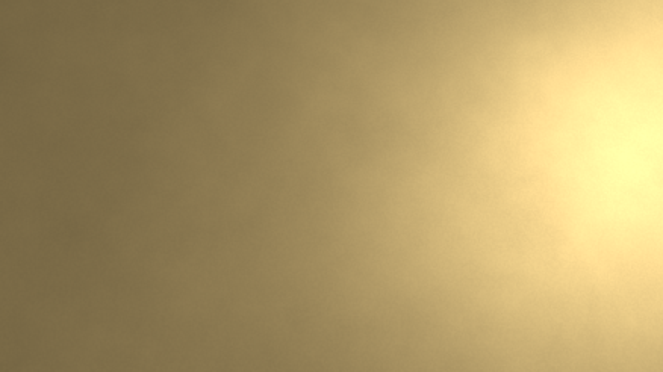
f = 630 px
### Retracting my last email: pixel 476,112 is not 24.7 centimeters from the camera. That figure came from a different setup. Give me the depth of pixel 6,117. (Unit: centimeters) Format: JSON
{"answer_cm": 20.4}

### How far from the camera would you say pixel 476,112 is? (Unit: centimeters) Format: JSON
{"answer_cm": 21.4}

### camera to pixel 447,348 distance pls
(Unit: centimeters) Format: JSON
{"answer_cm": 19}

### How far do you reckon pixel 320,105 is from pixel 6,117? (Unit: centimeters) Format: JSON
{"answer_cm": 10.1}

